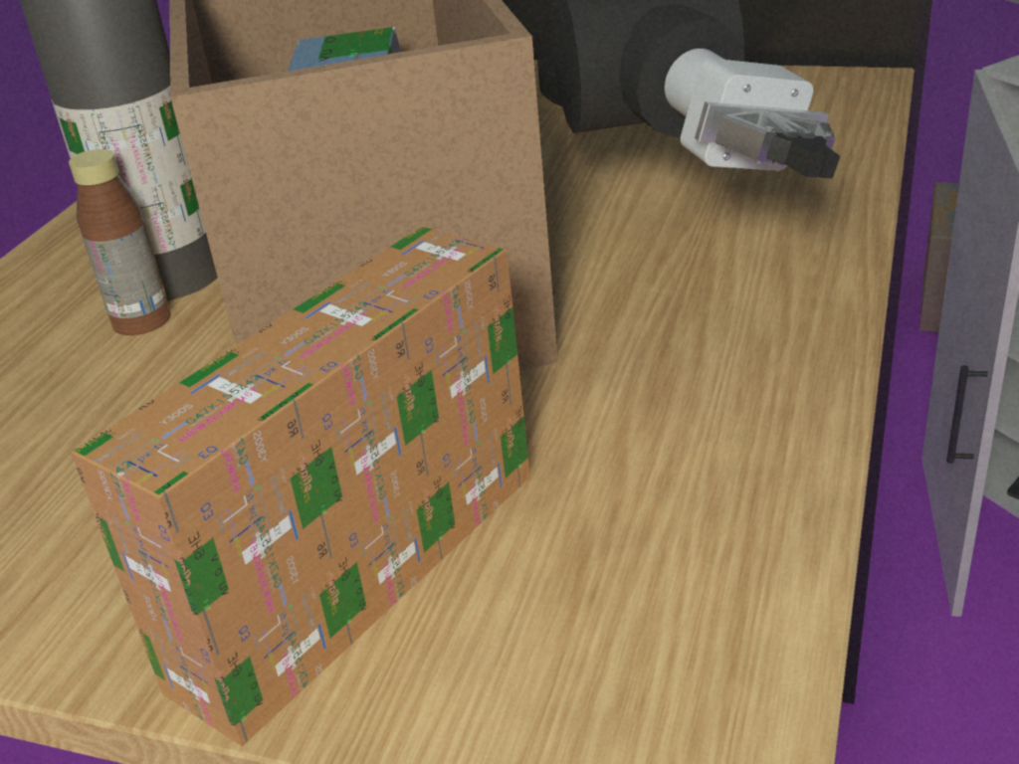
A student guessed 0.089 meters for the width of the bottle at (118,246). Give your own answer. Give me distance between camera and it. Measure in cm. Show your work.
True size: about 4.3 cm
Edges: (86, 251), (146, 232)
Apparent size = sqrt((146 - 86)^2 + (251 - 232)^2) = 63 px
Focal length: about 1190 px
Distance from the camera = focal length * true size / apparent size = 1190 * 4.3 / 63 = 81.2 cm
